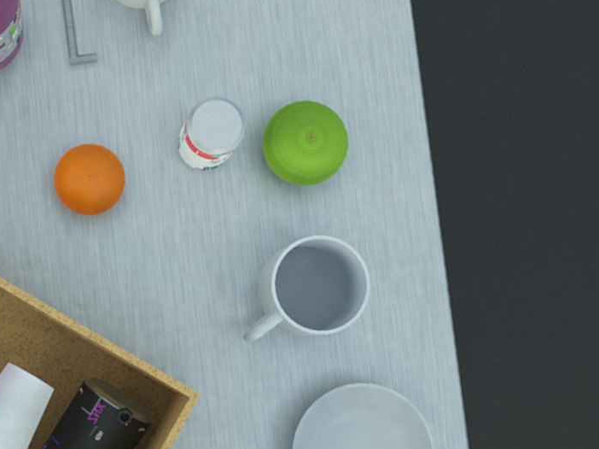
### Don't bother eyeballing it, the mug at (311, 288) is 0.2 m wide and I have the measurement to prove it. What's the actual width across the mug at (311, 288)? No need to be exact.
0.2 m.

